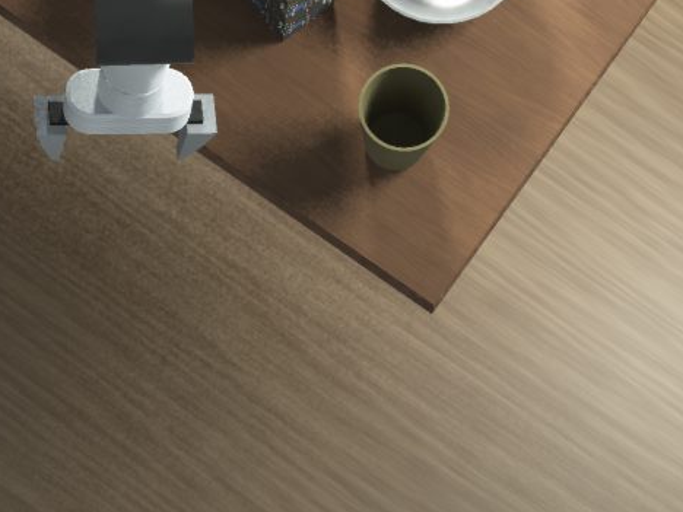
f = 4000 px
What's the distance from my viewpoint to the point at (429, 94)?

11.6 ft.

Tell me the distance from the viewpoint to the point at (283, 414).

14.2 ft.

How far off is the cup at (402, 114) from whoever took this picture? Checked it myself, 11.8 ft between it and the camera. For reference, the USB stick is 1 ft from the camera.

11.8 ft.

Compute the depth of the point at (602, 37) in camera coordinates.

11.9 ft.

